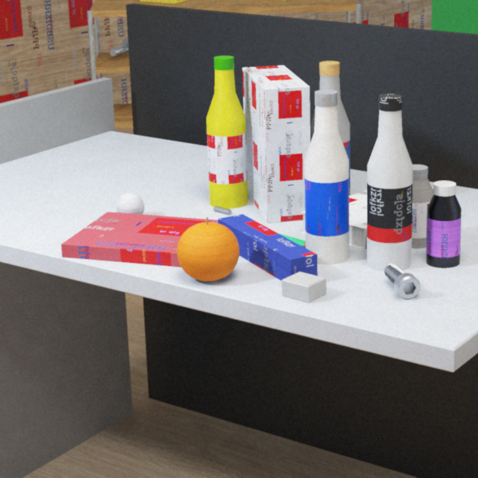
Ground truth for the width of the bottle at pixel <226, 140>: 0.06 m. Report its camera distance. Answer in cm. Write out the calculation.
Physical size = 6.0 cm (from the question)
Edges: (207, 132), (245, 131)
Size in pixels = √((245 - 207)² + (132 - 131)²) = 38 px
Focal length ≈ 1250 px
Depth = focal length × physical size / size in pixels = 1250 × 6.0 / 38 = 197.4 cm
